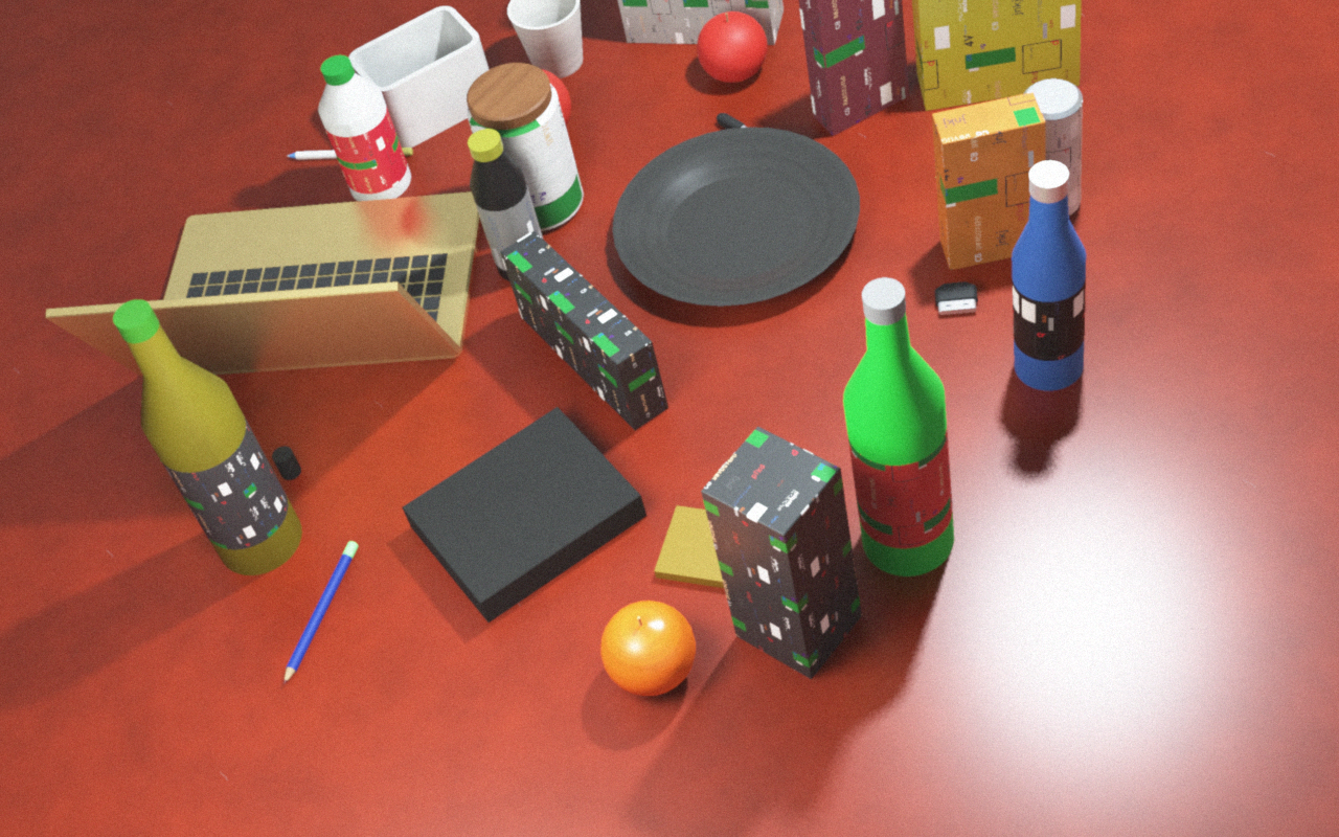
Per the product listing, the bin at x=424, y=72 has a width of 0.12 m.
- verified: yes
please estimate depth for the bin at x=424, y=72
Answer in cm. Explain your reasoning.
Physical size = 12.0 cm (from the question)
Edge pixels: (384, 98), (482, 46)
Size in pixels = √((482 − 384)² + (98 − 46)²) = 111 px
Focal length ≈ 1860 px
Depth = focal length × physical size / size in pixels = 1860 × 12.0 / 111 = 201.1 cm
